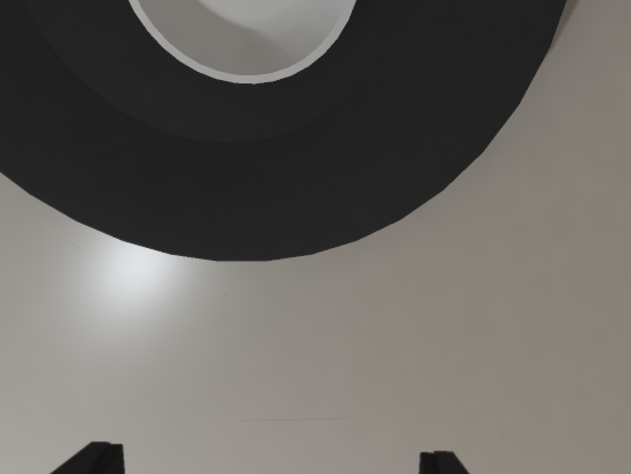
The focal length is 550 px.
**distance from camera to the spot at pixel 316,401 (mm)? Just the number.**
329

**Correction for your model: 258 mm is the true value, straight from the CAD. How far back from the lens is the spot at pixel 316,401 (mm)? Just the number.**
258

